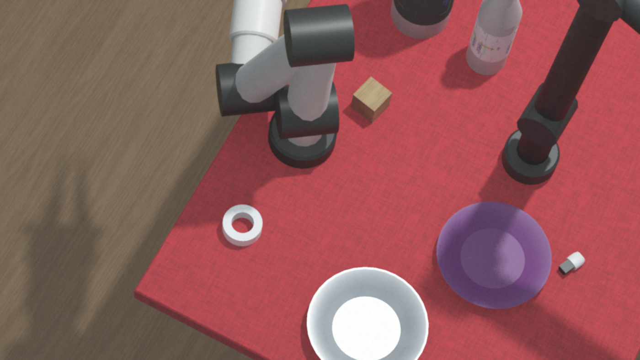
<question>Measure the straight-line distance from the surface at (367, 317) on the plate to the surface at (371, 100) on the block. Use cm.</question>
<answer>Approximately 32 centimetres.</answer>
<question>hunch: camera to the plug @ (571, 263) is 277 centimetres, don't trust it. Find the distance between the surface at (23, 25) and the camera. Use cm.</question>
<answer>Approximately 359 centimetres.</answer>
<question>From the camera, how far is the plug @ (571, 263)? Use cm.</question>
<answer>Approximately 269 centimetres.</answer>
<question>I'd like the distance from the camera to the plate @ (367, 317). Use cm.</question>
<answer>Approximately 264 centimetres.</answer>
